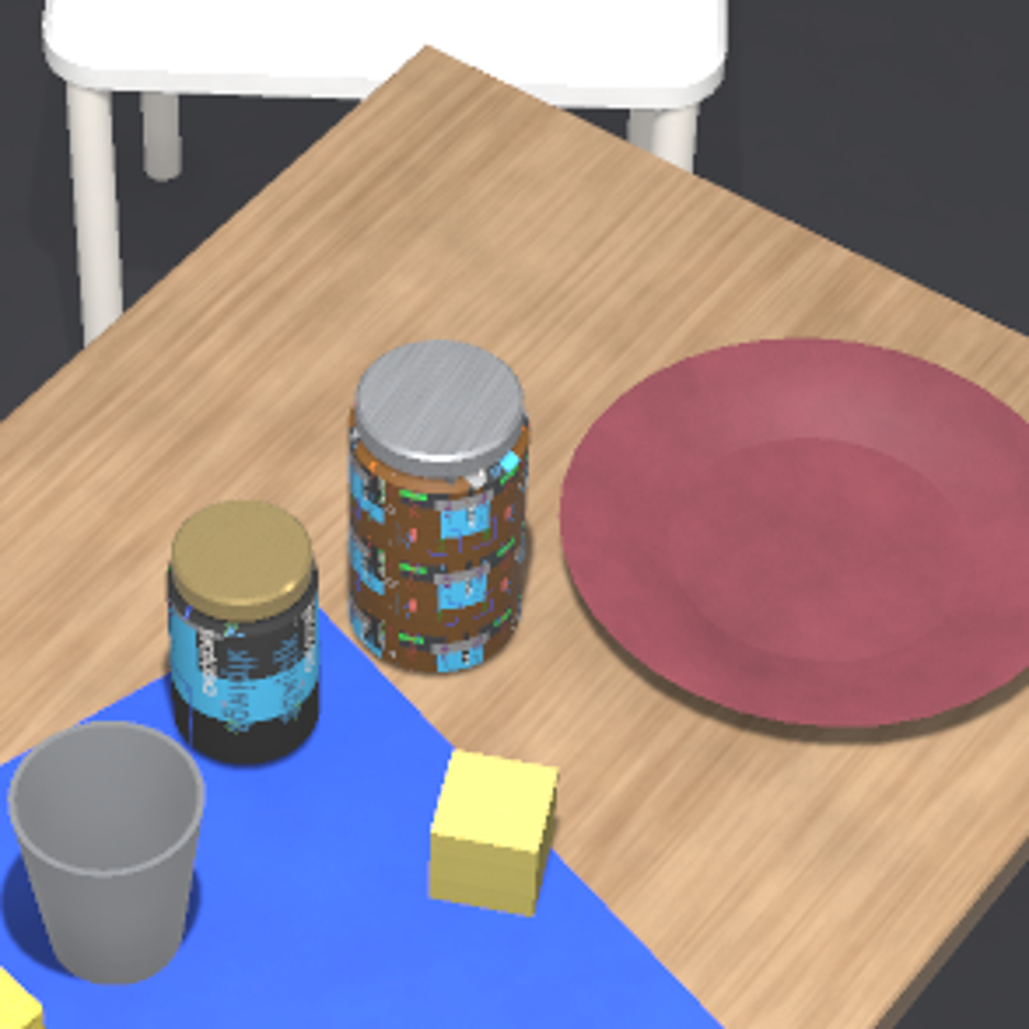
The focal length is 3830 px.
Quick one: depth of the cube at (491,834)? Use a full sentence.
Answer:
Relative to the camera, the cube at (491,834) sits at a depth of 1.7 meters.
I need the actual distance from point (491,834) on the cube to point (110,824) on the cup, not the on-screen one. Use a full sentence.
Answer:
The Euclidean distance from point (491,834) on the cube to point (110,824) on the cup measures 0.17 meters.
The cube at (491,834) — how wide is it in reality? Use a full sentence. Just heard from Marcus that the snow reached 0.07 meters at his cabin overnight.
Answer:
In reality, the cube at (491,834) is 0.05 meters wide.
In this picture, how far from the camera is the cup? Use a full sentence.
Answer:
The distance from the camera to the cup is 1.72 meters.
